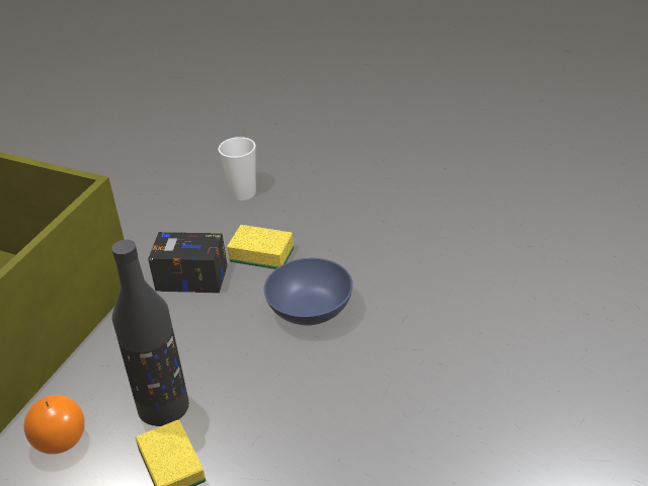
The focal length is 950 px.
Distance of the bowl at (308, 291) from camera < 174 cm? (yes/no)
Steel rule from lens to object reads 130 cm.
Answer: yes
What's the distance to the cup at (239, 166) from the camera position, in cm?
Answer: about 144 cm
